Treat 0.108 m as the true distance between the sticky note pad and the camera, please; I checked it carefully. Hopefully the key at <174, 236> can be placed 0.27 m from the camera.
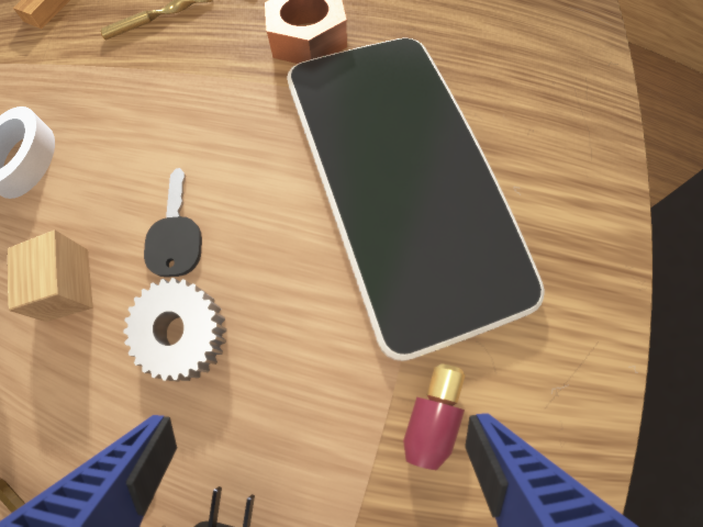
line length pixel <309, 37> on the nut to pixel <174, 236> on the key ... 0.109 m
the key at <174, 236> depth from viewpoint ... 0.179 m
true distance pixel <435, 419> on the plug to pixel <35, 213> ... 0.21 m
